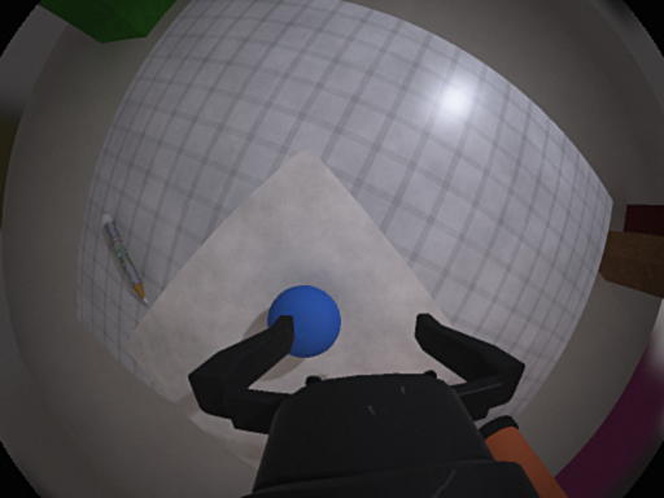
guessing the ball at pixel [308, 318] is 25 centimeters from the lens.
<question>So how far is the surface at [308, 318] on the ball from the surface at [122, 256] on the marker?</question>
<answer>22.7 centimeters</answer>
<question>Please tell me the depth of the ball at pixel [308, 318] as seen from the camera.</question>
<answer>15.1 centimeters</answer>
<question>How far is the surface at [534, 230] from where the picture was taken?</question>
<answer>19.3 centimeters</answer>
